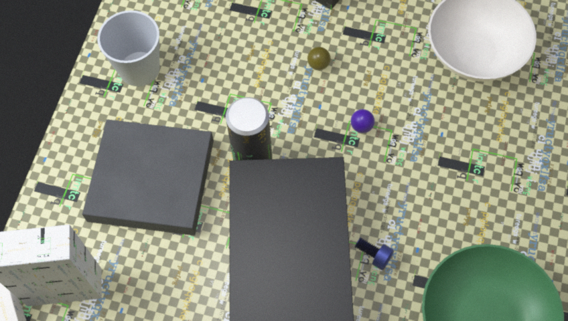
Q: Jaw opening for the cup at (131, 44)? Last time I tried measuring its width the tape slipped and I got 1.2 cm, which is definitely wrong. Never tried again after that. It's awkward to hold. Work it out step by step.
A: Depth ~ 112.8 cm
Opposite edges: (100, 48), (159, 48)
Size in the image = 159 - 100 = 59 px
Focal length ~ 840 px
True size = depth * size in the image / focal length = 112.8 * 59 / 840 = 7.9 cm
